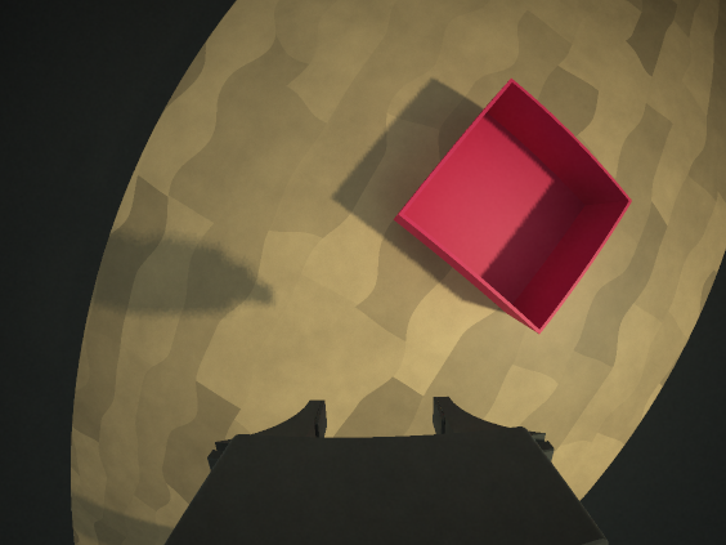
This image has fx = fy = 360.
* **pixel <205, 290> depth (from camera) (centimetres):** 31
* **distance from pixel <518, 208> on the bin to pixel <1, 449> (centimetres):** 282
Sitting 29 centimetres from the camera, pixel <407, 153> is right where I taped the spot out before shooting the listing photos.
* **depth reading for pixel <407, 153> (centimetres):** 29
